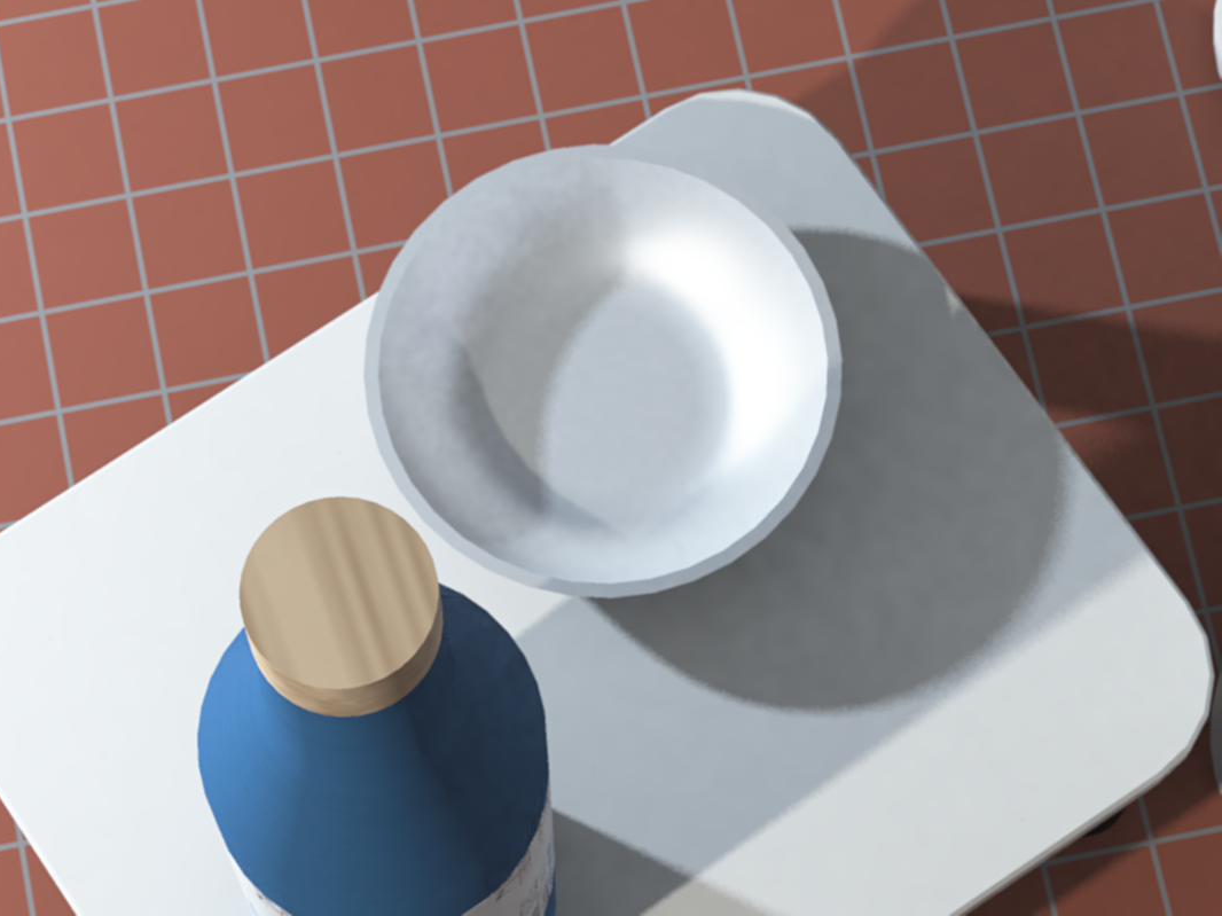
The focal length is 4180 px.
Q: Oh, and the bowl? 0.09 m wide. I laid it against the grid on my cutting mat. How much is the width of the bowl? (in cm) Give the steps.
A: Real size ≈ 9.0 cm (from the question)
Answer: 9.0 cm
